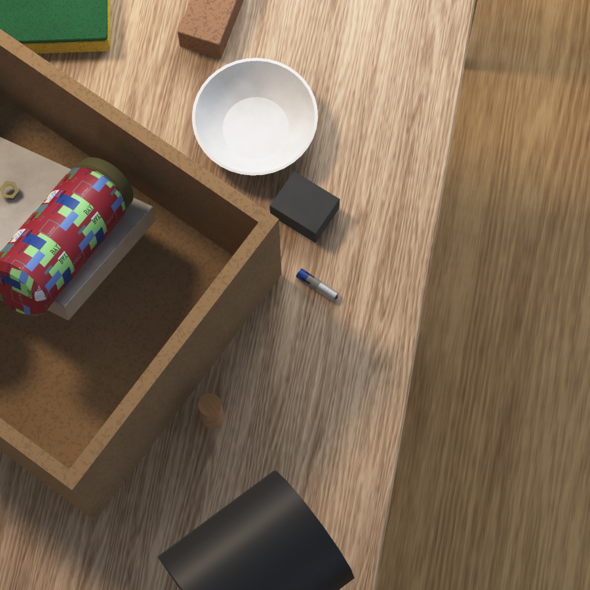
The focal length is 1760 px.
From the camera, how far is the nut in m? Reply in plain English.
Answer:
Maybe 1.69 metres.
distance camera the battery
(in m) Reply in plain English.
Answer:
1.71 metres or so.
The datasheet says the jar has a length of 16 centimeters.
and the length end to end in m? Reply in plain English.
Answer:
Using the given value, 0.16 metres.
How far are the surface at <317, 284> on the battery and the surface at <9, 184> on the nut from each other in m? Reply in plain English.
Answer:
It comes to 0.31 metres.
